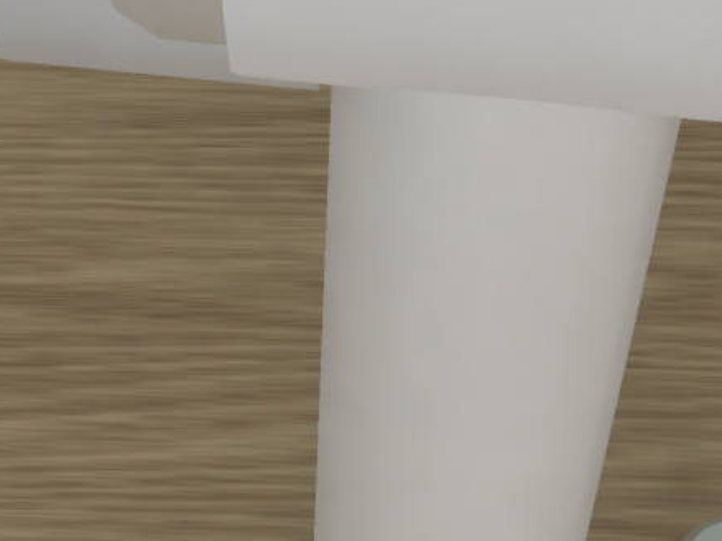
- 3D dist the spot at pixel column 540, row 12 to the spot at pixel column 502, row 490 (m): 0.153
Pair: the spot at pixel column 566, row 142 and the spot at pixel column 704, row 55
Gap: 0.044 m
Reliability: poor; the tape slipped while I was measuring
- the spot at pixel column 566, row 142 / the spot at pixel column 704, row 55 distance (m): 0.043
